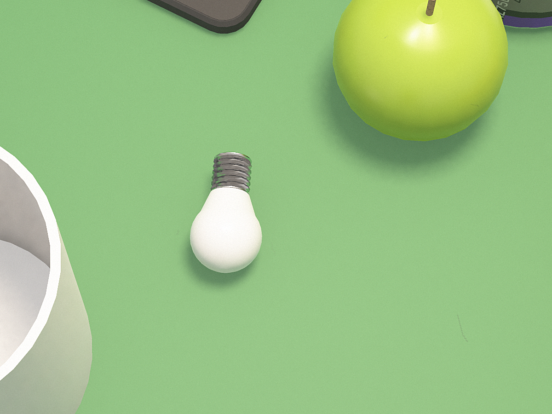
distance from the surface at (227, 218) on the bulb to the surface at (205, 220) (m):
0.008
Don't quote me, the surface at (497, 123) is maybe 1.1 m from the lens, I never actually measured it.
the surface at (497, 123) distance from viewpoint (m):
0.527
